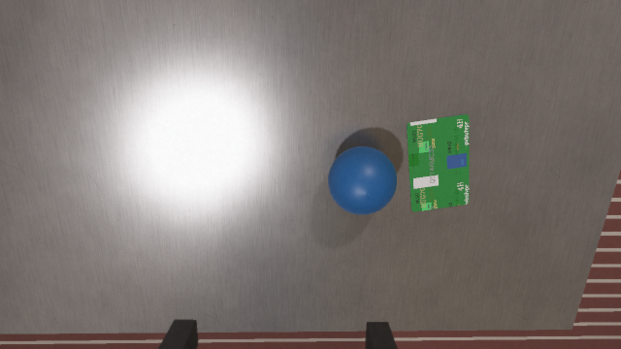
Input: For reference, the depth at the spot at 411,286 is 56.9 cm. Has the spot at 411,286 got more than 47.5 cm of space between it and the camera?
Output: yes
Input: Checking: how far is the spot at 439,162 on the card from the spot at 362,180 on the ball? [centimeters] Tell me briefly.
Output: Straight line: 12.7 cm.
